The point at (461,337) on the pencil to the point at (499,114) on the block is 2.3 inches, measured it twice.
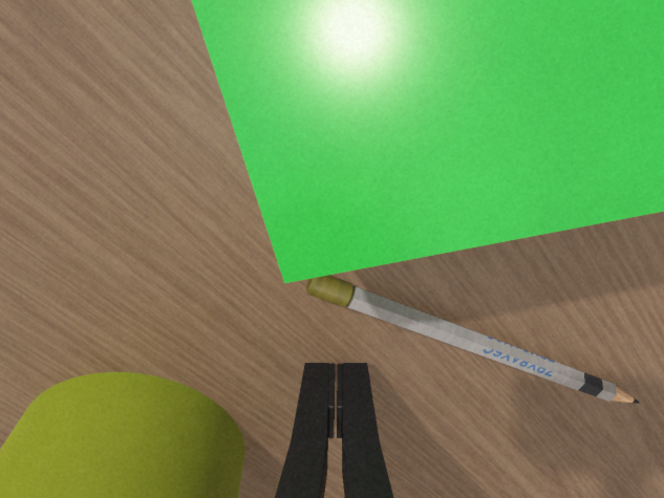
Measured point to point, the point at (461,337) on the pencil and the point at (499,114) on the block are 2.3 inches apart.
